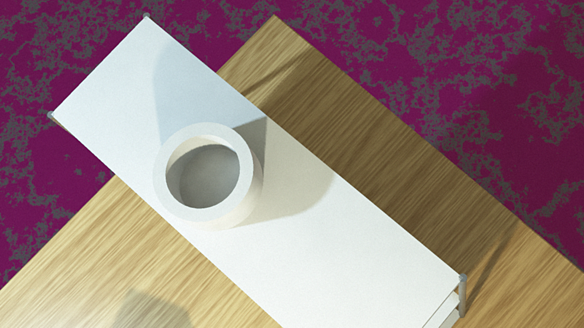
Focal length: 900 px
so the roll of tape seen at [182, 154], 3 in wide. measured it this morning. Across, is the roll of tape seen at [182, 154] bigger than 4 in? no
